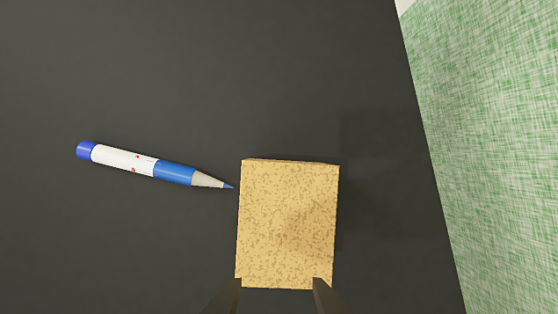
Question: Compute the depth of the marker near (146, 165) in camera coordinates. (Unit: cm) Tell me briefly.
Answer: The depth of the marker near (146, 165) is 20.5 cm.

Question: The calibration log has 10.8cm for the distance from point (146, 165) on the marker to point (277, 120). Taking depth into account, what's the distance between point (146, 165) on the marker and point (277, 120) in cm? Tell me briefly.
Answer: Straight-line distance, point (146, 165) on the marker to point (277, 120): 10.8 cm.

